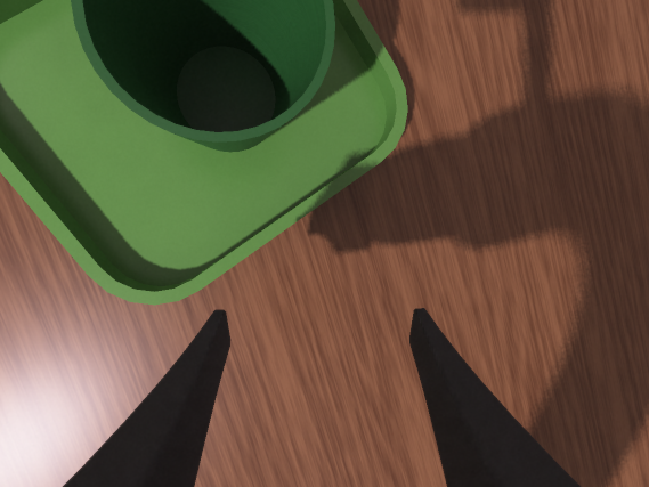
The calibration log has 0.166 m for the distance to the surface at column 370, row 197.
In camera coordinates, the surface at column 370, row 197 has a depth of 0.166 m.
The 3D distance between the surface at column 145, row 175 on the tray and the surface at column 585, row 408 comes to 0.249 m.
